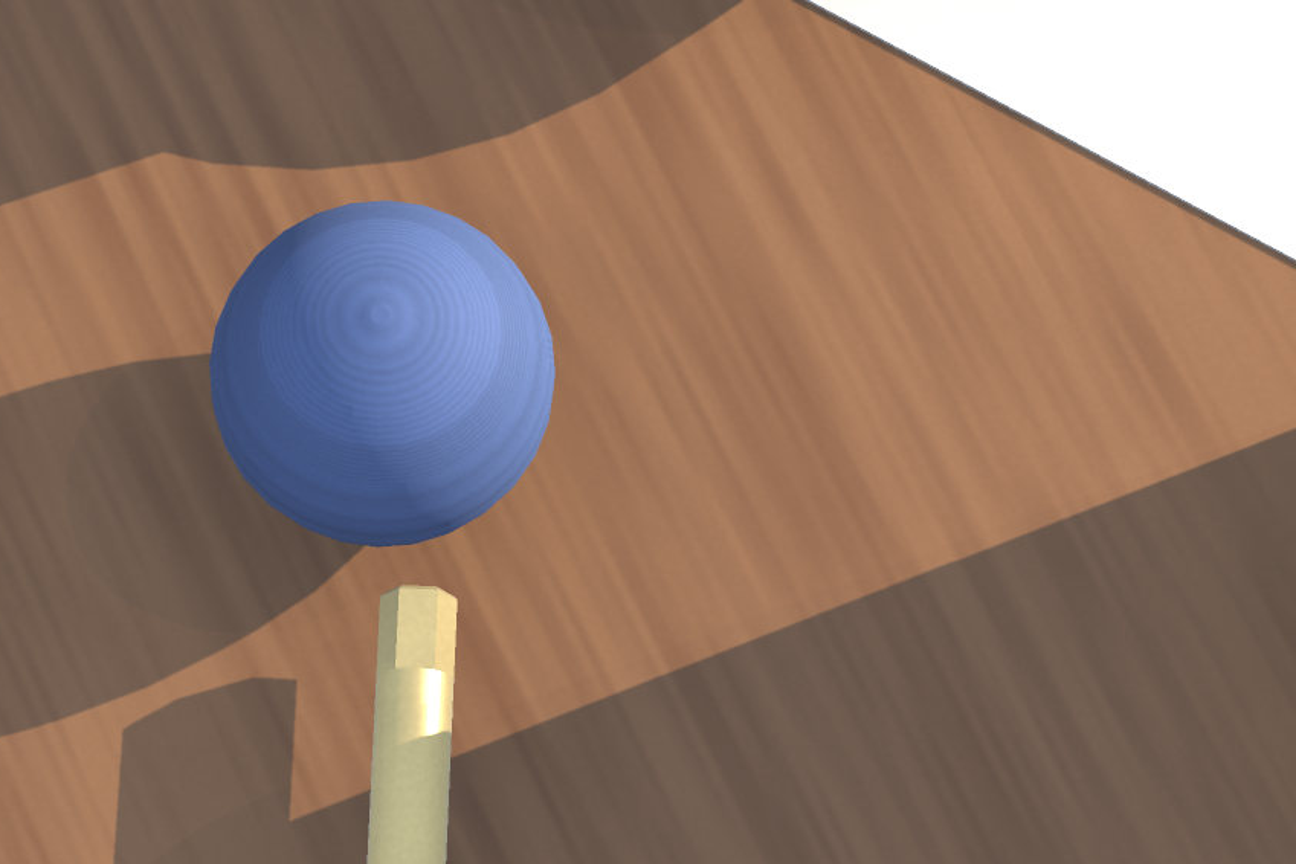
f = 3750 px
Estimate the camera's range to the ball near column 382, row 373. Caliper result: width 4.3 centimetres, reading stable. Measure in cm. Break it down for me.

True span ≈ 4.3 cm (from the question)
Endpoints: (260, 252), (503, 495)
Apparent span = √((503 − 260)² + (495 − 252)²) = 344 px
Depth = focal length × true span / apparent span = 3750 × 4.3 / 344 = 46.9 cm
